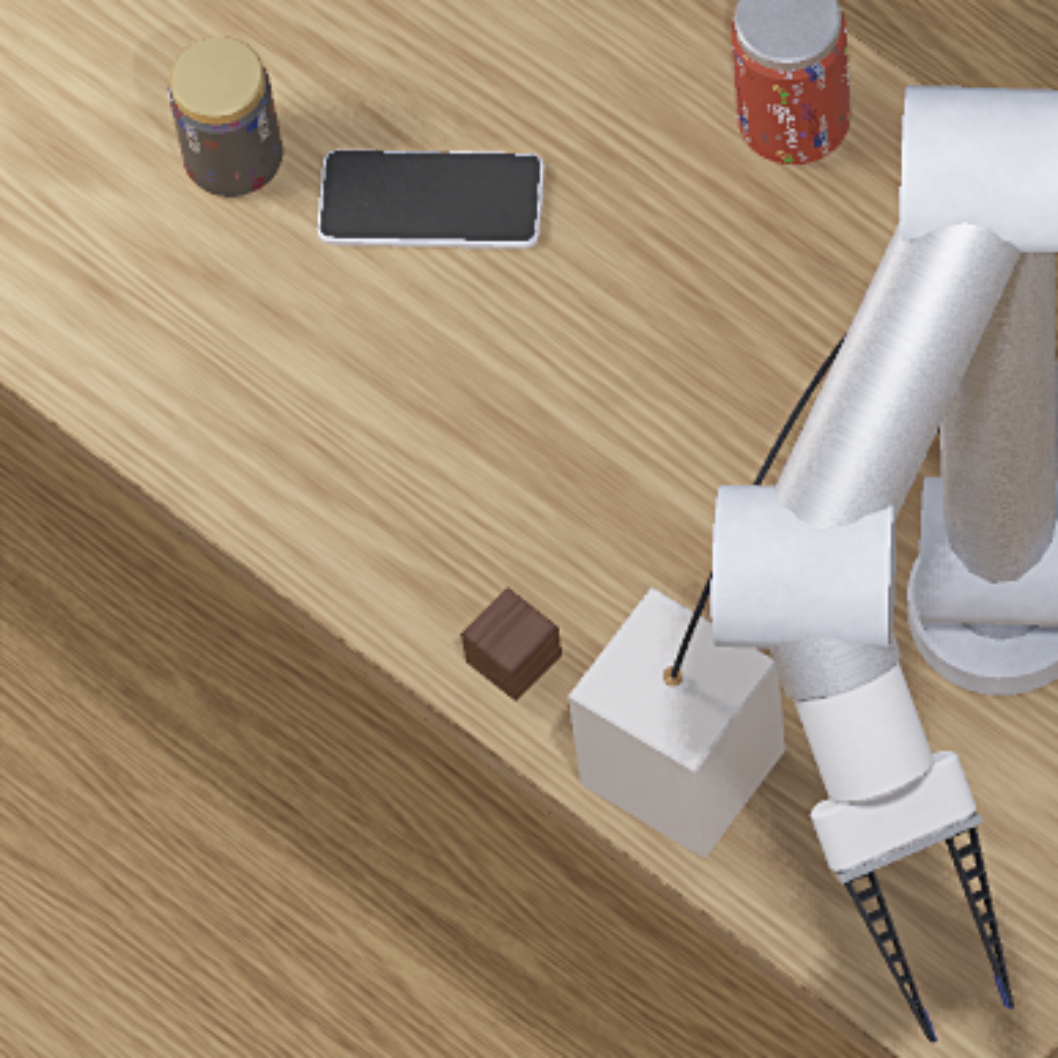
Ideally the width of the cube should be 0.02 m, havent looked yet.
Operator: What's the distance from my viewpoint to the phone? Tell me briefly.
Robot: Roughly 4.69 m.
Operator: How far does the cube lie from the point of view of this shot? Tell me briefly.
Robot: It's 4.46 m away.
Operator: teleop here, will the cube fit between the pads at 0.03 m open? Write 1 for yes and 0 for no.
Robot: 0
